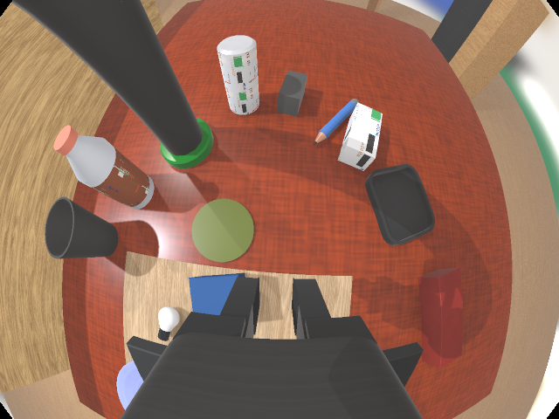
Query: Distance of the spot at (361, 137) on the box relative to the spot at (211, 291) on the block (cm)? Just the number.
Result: 28.3
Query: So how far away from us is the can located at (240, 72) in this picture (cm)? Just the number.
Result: 24.3
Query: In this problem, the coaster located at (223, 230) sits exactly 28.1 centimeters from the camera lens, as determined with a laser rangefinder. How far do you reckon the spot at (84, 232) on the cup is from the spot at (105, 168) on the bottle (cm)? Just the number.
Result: 9.2
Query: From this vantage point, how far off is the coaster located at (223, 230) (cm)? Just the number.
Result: 28.1
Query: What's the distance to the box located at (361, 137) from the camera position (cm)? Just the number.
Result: 28.1
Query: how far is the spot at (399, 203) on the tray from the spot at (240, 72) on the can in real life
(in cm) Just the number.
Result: 30.9
